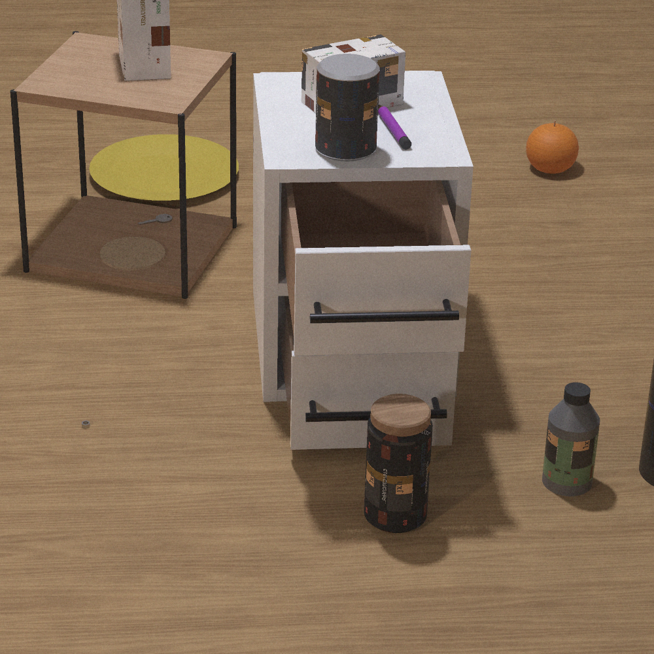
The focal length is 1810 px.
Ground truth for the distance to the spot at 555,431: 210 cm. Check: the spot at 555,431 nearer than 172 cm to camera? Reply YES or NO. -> NO
